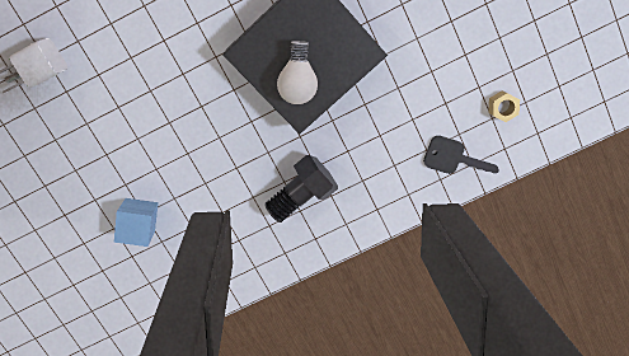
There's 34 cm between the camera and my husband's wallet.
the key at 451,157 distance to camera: 43 cm.
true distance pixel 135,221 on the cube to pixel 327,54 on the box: 18 cm.
